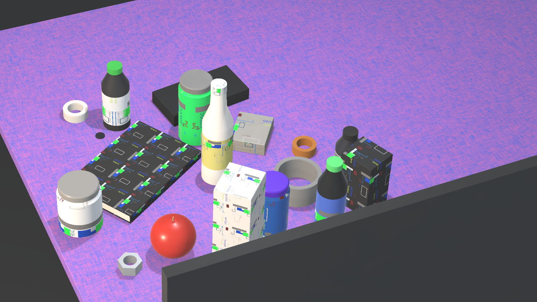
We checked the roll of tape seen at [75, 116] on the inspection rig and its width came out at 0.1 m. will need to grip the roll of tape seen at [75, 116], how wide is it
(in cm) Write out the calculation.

Real size: about 10.0 cm (given)
There's nothing to calculate: the width is 10.0 cm.
